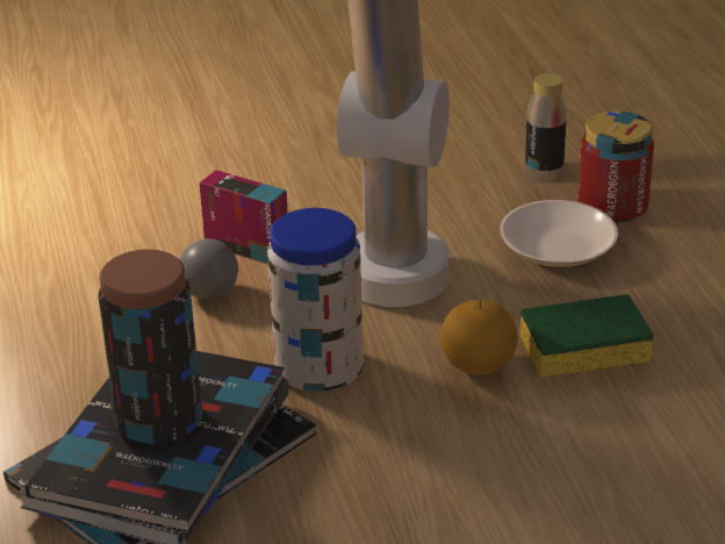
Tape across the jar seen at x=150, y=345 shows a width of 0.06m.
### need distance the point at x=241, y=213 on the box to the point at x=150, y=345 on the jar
0.31m

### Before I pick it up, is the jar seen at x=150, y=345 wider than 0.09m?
nope

